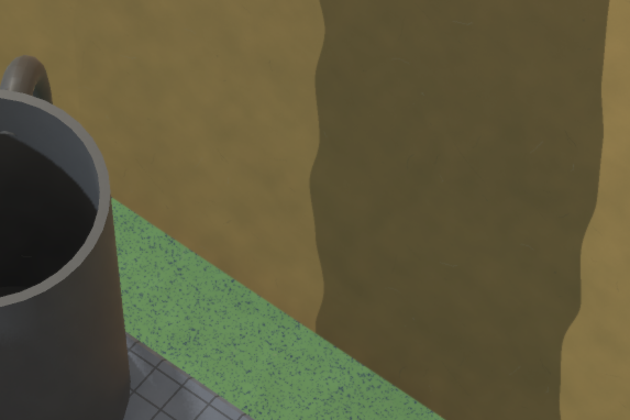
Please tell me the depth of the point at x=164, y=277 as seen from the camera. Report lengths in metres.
1.842 meters.
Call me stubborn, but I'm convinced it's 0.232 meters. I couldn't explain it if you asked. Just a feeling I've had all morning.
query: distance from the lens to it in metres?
1.842 meters.
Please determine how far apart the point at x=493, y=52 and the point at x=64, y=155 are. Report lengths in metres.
0.549 meters.
